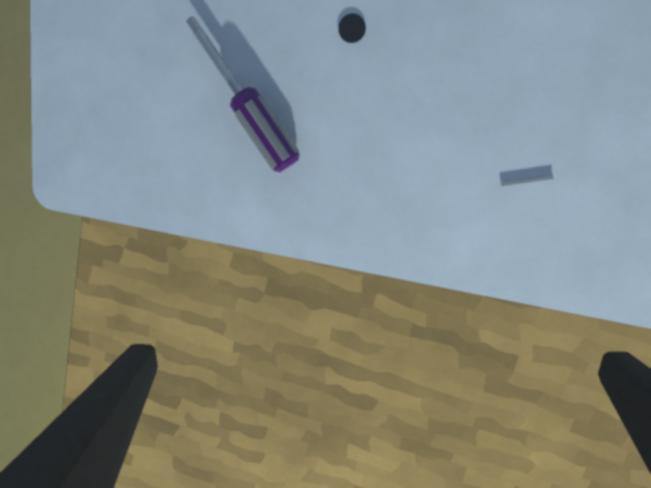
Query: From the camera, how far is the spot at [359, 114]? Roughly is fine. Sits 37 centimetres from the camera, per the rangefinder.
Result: 37 centimetres
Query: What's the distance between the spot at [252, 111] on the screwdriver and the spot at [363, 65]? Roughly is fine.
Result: about 8 centimetres
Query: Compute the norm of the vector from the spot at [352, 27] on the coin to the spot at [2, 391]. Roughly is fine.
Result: about 161 centimetres
